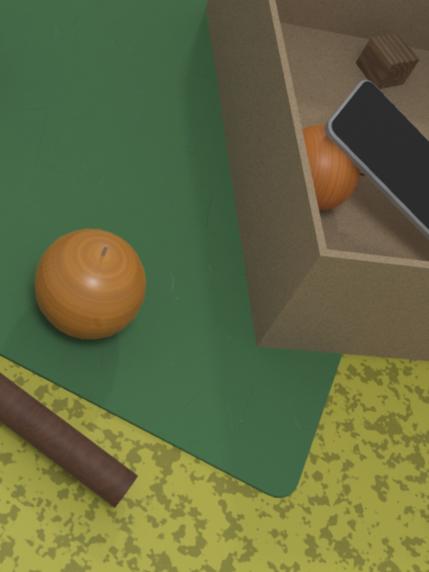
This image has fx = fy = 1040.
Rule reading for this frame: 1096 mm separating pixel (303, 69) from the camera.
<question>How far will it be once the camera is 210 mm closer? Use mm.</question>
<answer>886 mm.</answer>
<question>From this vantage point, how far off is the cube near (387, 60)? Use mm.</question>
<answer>1088 mm.</answer>
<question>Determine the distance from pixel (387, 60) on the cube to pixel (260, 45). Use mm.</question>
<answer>208 mm.</answer>
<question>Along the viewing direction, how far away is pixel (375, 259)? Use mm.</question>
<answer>789 mm.</answer>
